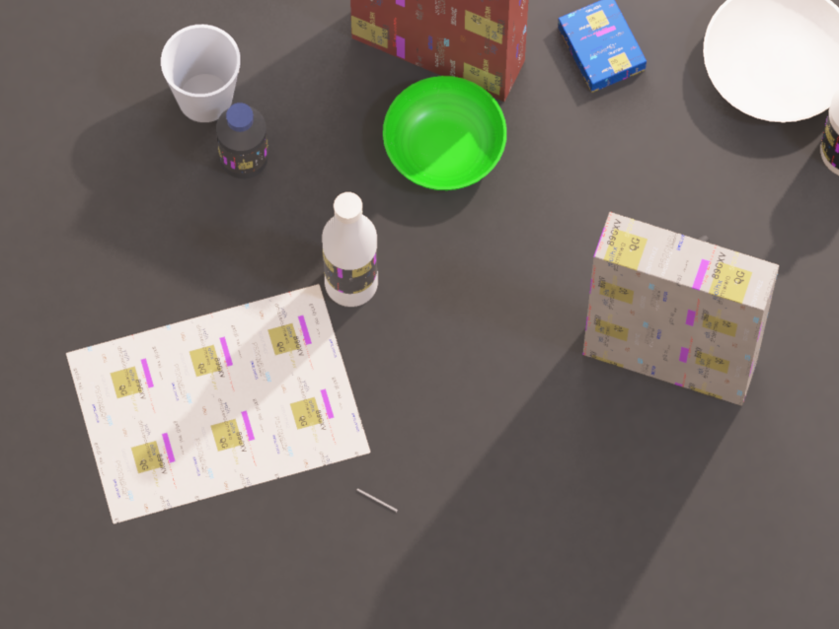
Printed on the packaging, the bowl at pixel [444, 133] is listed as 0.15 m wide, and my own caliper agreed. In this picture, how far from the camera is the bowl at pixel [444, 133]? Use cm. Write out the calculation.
True size ≈ 15.0 cm (as stated)
Edge pixels: (383, 133), (505, 133)
Size in the image = 505 - 383 = 122 px
Focal length ≈ 4000 px
Distance = focal length × true size / size in the image = 4000 × 15.0 / 122 = 491.8 cm
